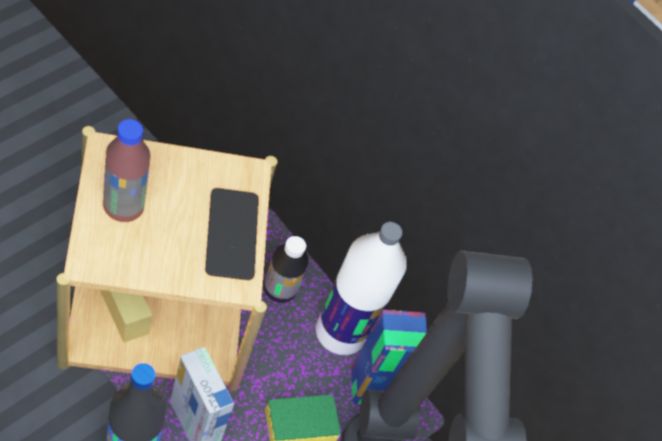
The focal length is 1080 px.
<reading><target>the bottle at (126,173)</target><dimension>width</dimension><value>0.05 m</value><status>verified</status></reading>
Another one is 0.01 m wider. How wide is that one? 0.06 m.
